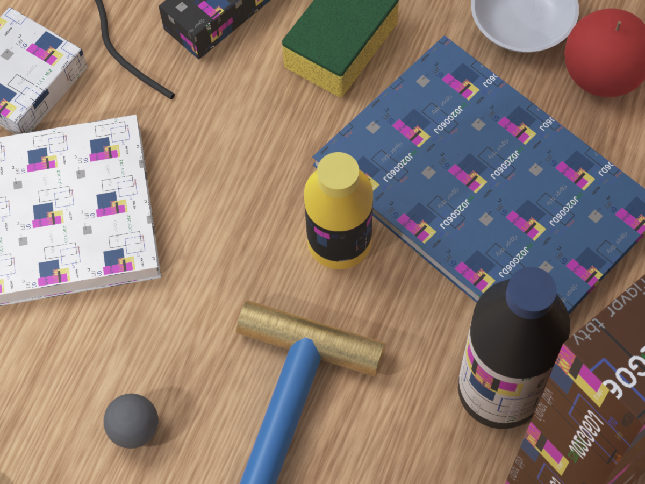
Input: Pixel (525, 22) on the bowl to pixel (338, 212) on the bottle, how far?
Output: 11.3 in.
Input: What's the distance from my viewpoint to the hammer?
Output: 37.6 in.
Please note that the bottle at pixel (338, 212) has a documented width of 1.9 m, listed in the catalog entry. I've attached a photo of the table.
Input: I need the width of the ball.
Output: 1.5 in.
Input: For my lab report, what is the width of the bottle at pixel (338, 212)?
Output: About 1.9 in, going by the photo. Is 1.9 m a typo?
